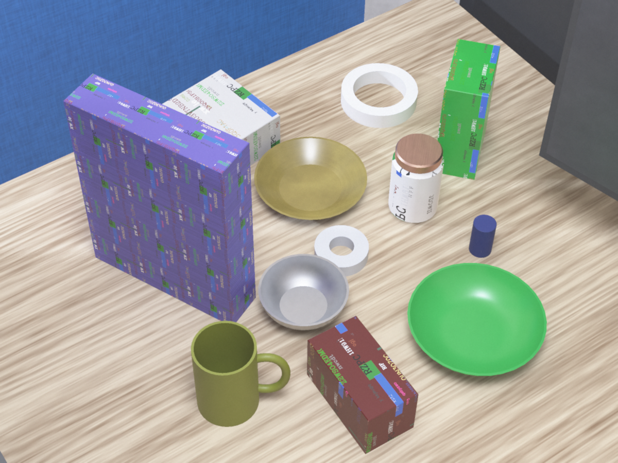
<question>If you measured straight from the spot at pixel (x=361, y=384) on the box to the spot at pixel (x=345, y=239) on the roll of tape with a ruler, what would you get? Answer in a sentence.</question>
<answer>Taking depth into account, the spot at pixel (x=361, y=384) on the box and the spot at pixel (x=345, y=239) on the roll of tape are 0.26 meters apart.</answer>
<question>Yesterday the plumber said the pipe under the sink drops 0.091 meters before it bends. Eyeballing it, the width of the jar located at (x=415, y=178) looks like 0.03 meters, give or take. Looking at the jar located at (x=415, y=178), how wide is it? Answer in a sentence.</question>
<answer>The span of the jar located at (x=415, y=178) from edge to edge is 0.06 meters.</answer>
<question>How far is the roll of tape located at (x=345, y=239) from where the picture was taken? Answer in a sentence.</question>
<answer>The distance from the camera to the roll of tape located at (x=345, y=239) is 1.51 meters.</answer>
